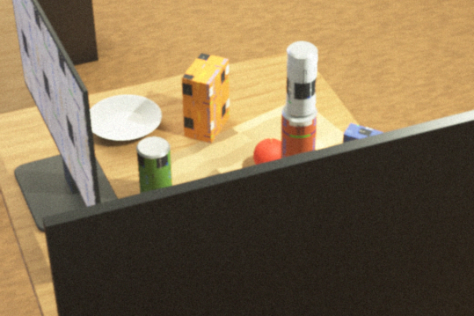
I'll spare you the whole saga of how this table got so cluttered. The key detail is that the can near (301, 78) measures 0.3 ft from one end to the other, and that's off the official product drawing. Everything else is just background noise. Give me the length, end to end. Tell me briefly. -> 0.3 ft, as you mentioned.
